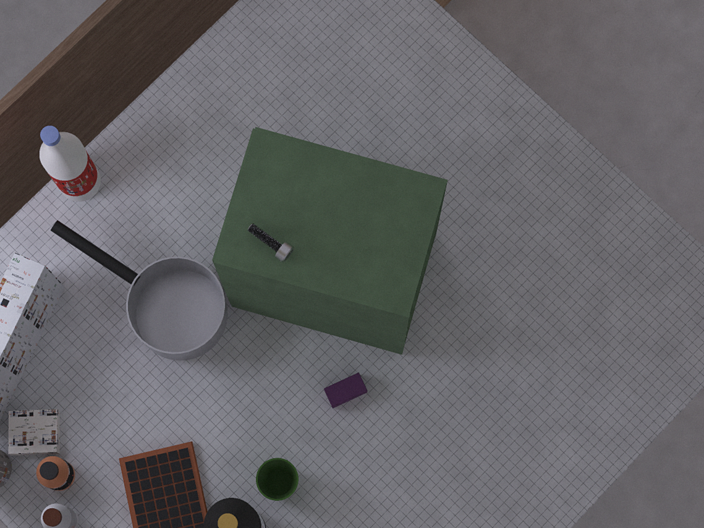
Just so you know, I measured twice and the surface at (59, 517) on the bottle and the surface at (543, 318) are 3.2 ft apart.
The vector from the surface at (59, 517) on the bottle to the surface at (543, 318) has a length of 3.2 ft.
